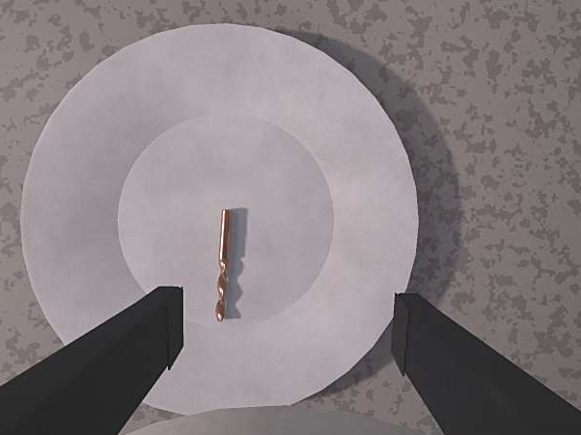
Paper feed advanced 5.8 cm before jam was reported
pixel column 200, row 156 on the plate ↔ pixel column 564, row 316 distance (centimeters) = 27.4
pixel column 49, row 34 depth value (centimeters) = 25.7
